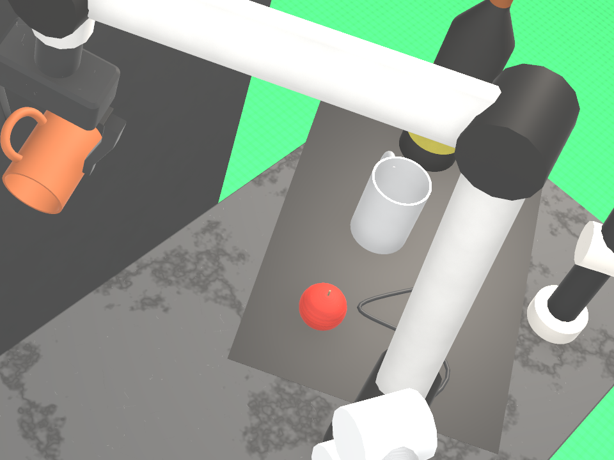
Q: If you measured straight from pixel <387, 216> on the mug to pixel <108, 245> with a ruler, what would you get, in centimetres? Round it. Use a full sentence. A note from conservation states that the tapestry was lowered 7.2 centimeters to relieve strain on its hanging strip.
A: The Euclidean distance from pixel <387, 216> on the mug to pixel <108, 245> measures 79 centimeters.
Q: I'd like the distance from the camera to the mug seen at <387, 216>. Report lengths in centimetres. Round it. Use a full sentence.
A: The depth of the mug seen at <387, 216> is 141 centimeters.
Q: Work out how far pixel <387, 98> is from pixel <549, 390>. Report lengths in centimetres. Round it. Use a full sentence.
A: As the crow flies, pixel <387, 98> to pixel <549, 390> is 70 centimeters.
